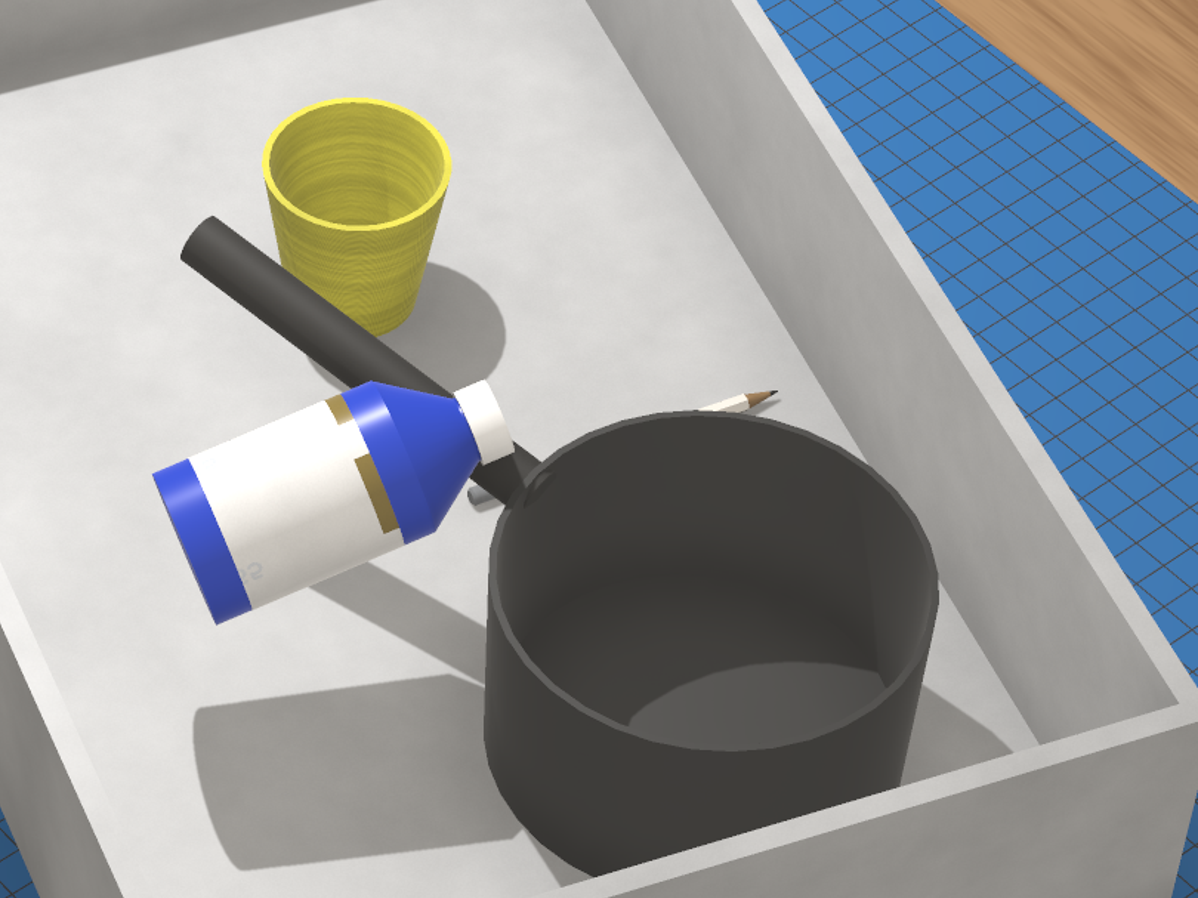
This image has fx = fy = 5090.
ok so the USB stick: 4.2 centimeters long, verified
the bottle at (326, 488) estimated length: 13 centimeters.
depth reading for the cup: 214 centimeters.
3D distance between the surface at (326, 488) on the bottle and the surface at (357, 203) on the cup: 26 centimeters.
